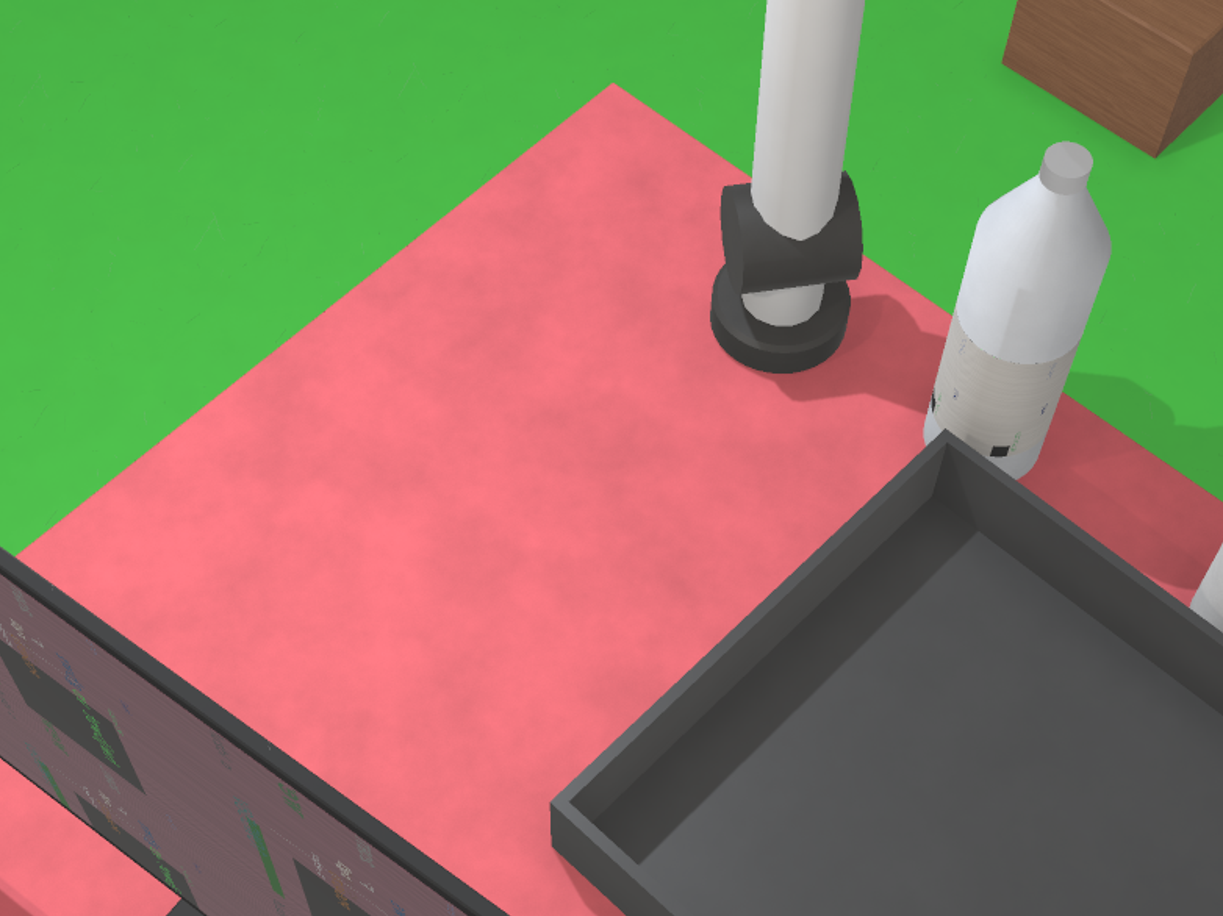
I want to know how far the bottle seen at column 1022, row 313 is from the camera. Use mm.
roughly 1293 millimetres
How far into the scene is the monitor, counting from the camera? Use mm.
roughly 972 millimetres
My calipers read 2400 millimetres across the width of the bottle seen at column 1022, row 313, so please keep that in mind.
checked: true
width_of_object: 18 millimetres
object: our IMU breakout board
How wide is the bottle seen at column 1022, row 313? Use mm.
2400 millimetres can't be right. It looks like about 85 millimetres.
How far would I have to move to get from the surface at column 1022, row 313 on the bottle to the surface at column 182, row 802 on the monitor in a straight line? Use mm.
roughly 645 millimetres
